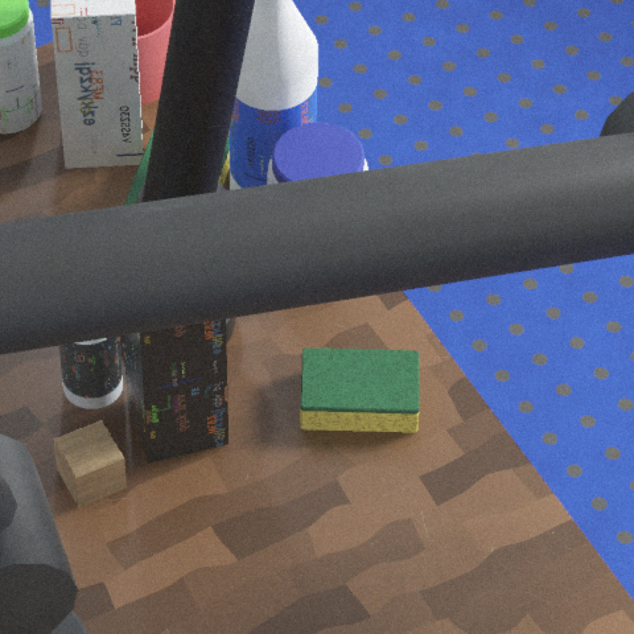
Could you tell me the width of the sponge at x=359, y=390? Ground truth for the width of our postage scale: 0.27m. Looks like 0.1m.
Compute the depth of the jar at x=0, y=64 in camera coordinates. It's 2.24m away.
